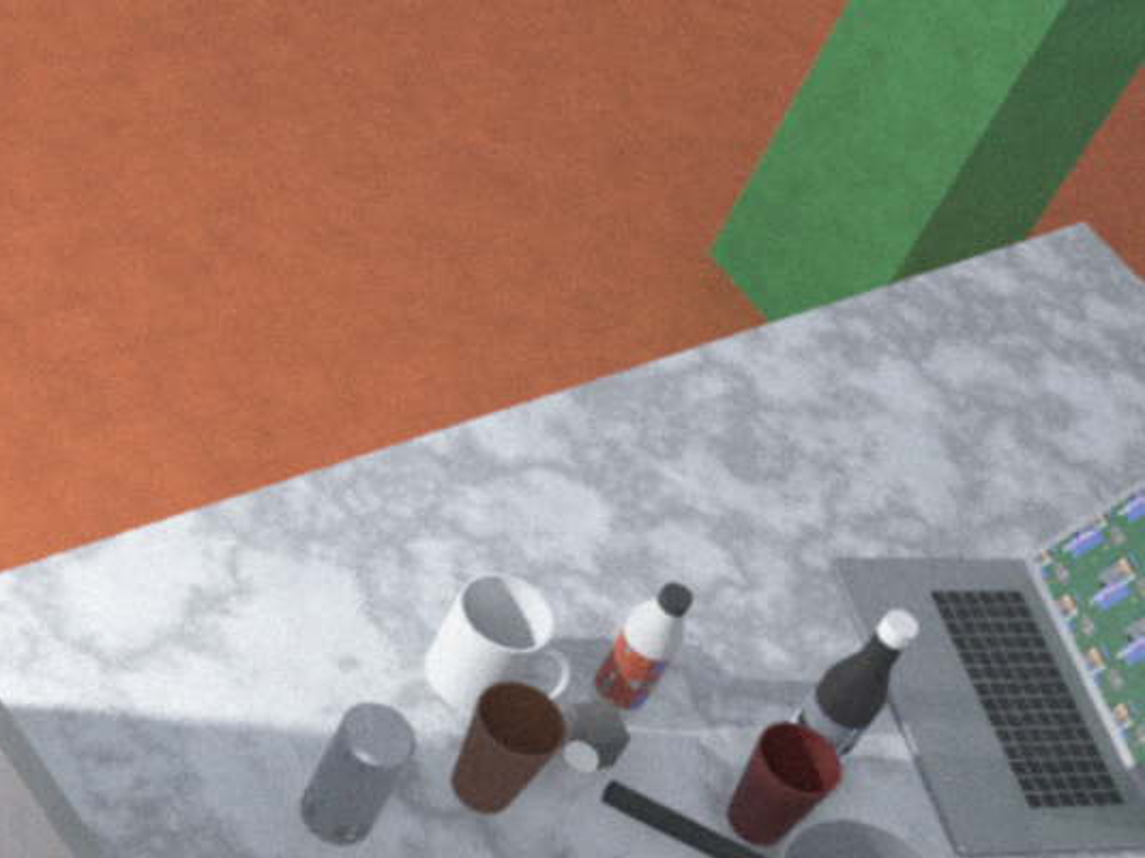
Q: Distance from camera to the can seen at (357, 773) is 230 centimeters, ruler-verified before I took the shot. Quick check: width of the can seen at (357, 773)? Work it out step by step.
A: Depth = 230.0 cm (as stated)
Edges: (322, 756), (391, 791)
Size in pixels = √((391 - 322)² + (791 - 756)²) = 77 px
Focal length ≈ 2830 px
True size = depth · size in pixels / focal length = 230.0 · 77 / 2830 = 6.3 cm
